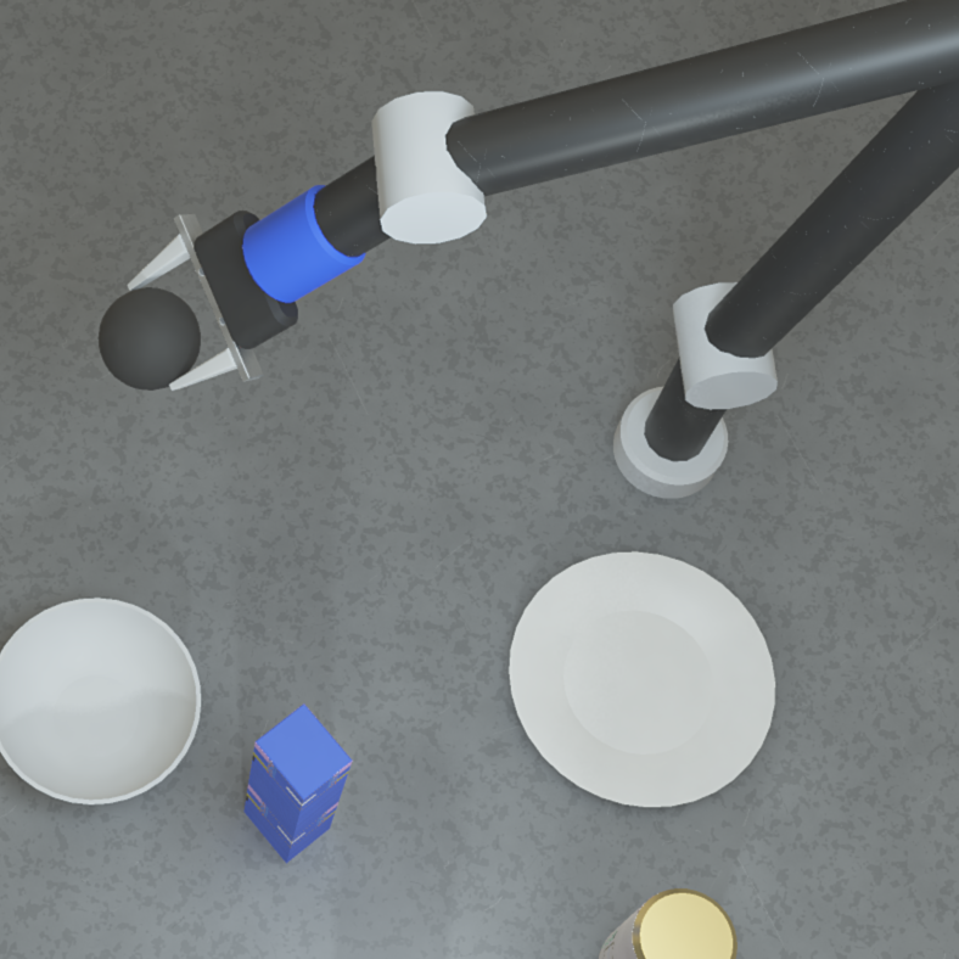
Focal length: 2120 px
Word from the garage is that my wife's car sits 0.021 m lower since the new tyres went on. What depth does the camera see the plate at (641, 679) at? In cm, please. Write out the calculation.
Real span ≈ 18.8 cm
Opposite edges: (521, 618), (763, 739)
Span in pixels = √((763 - 521)² + (739 - 618)²) = 271 px
Distance = focal length × real span / span in pixels = 2120 × 18.8 / 271 = 147.1 cm
